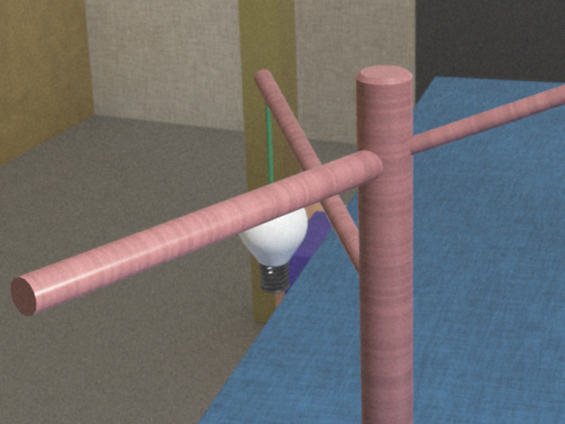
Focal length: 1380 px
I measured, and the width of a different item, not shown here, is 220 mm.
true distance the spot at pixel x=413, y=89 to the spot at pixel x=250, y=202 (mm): 3405
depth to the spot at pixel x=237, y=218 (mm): 509
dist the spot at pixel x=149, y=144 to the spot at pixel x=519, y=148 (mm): 2578
